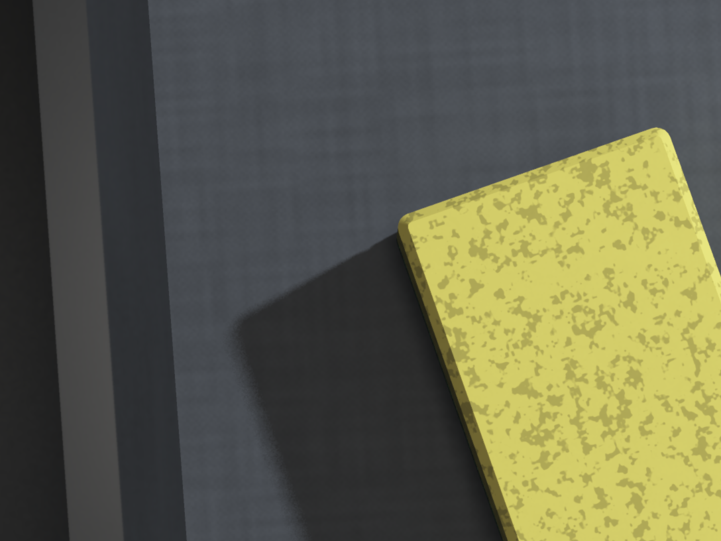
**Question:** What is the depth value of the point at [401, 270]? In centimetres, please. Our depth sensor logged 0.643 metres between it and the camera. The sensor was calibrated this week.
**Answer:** 64.3

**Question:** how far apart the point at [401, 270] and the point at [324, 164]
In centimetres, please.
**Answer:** 2.8

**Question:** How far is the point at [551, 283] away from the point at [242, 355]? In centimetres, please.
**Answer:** 7.1

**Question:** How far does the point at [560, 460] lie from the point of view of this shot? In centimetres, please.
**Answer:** 61

